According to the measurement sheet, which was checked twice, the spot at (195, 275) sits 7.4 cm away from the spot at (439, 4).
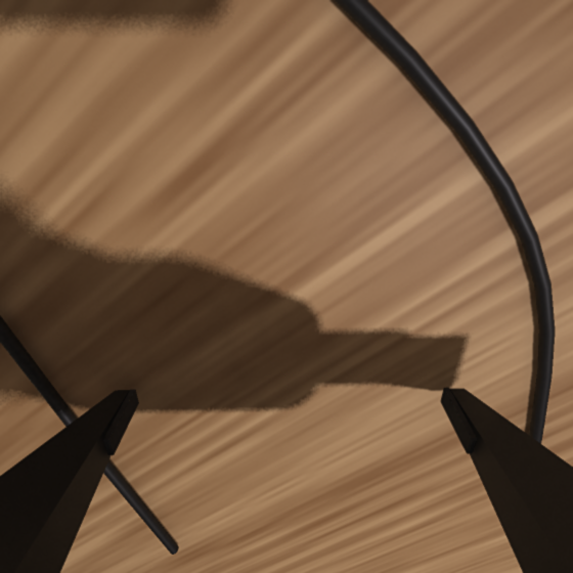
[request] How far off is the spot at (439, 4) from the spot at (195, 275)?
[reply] Straight line: 7.4 cm.
